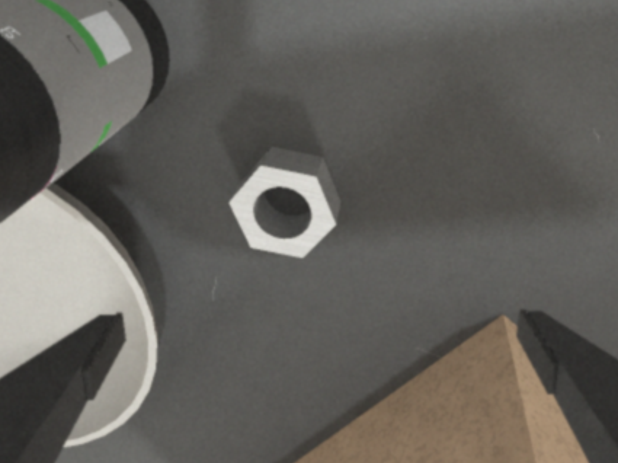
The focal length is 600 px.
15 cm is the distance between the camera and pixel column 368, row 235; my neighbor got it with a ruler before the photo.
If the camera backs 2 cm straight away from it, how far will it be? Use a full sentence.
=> Going by the figure you gave, it's 17 cm.
